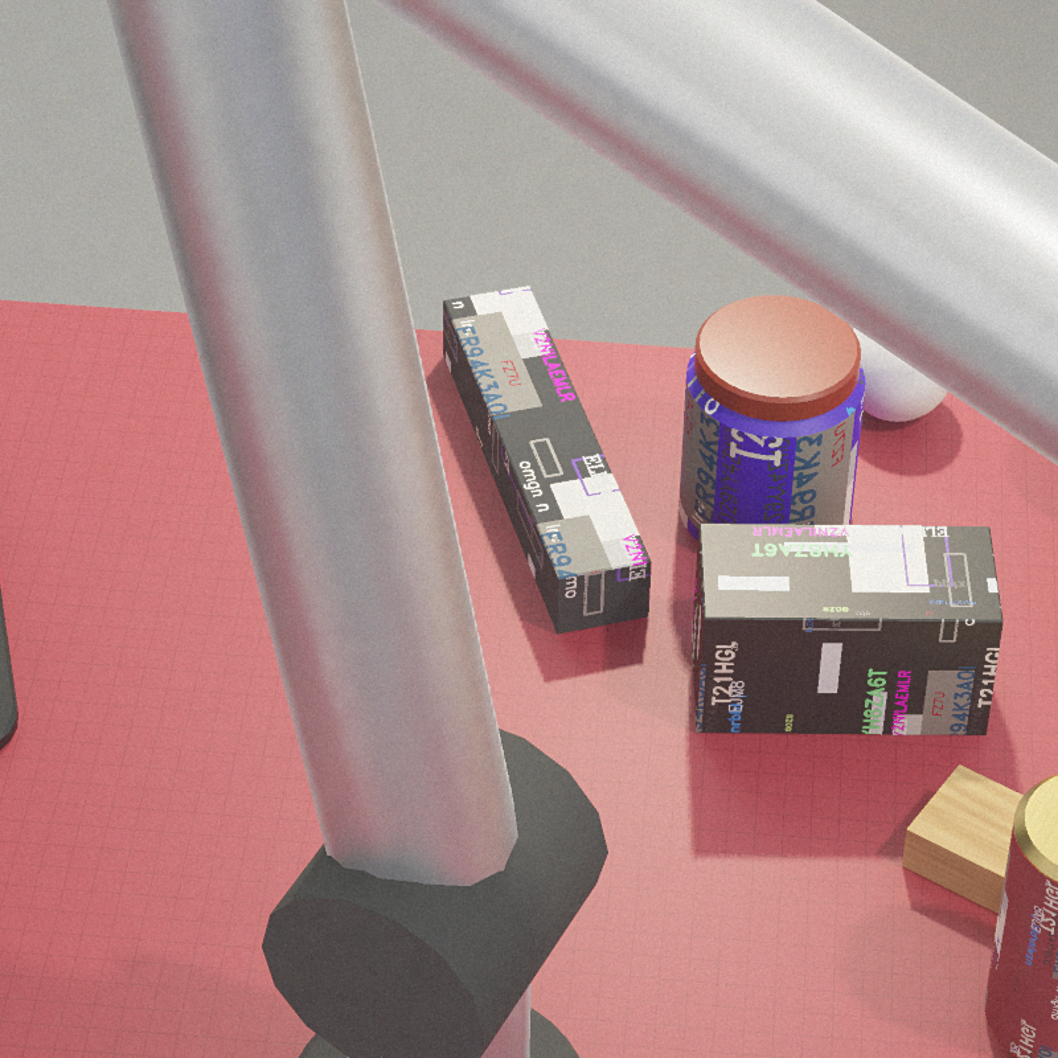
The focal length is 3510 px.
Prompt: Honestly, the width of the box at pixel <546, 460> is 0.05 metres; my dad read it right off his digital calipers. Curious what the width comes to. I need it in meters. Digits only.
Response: 0.05

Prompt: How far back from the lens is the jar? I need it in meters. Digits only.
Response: 1.54

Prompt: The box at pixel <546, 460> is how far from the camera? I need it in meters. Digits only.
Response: 1.6

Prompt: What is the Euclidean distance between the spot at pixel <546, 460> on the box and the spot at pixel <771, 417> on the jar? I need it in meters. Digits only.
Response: 0.12

